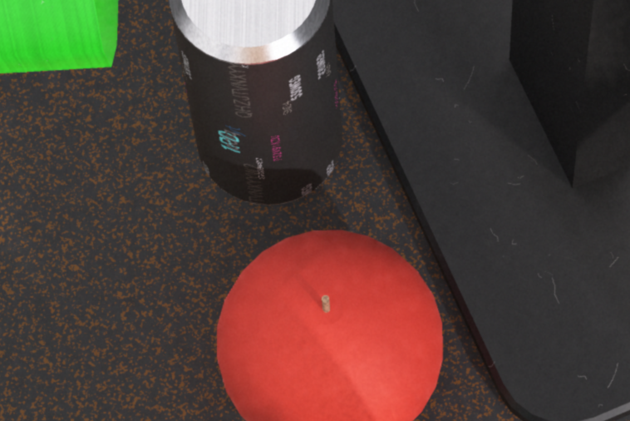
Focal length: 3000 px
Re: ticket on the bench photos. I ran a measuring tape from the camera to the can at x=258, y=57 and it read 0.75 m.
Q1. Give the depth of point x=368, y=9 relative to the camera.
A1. 0.855 m

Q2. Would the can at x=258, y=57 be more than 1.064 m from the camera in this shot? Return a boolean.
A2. false

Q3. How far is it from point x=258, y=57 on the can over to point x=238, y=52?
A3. 0.005 m

